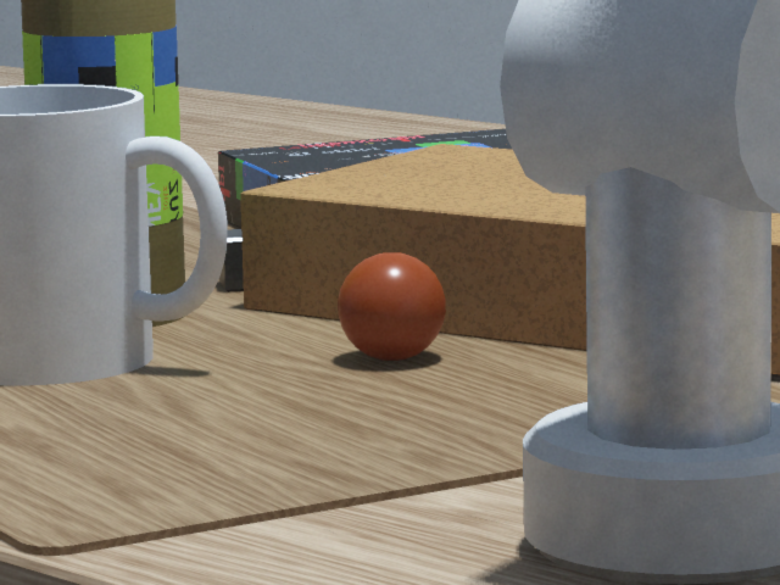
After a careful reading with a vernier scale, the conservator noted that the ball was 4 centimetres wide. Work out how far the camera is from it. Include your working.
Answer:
Physical size = 4.0 cm (your figure)
Endpoints: (338, 306), (445, 306)
Size in pixels = 445 − 338 = 107 px
Focal length ≈ 3110 px
Depth = focal length × physical size / size in pixels = 3110 × 4.0 / 107 = 116.3 cm
